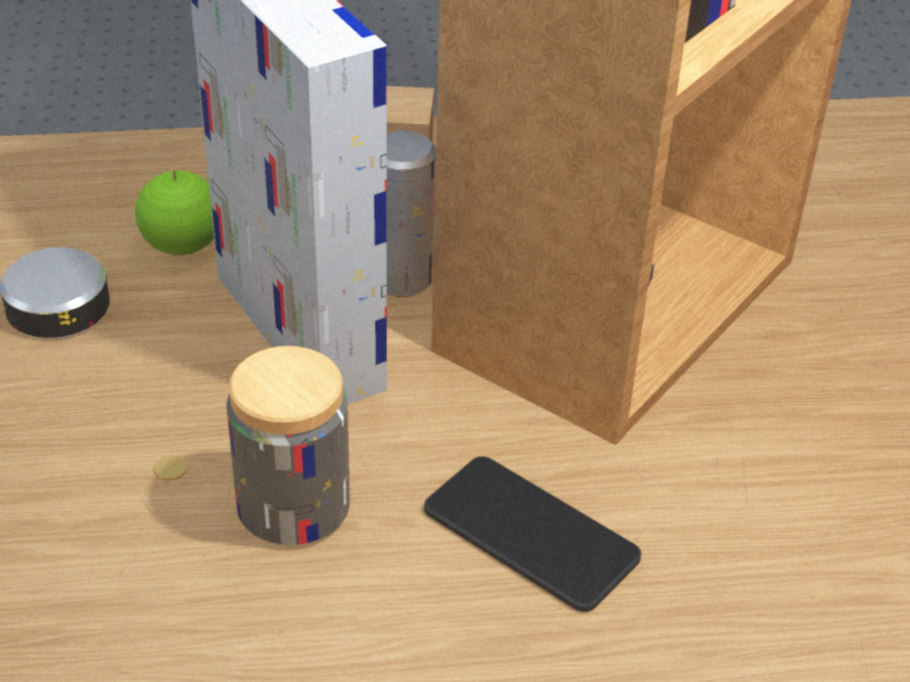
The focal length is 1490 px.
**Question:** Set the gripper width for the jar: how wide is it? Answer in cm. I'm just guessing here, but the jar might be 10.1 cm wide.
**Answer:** 7.8

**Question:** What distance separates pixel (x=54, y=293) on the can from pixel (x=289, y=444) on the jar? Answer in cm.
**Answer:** 32.2

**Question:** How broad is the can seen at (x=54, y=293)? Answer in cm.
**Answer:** 8.3

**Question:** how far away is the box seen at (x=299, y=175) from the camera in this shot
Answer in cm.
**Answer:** 101

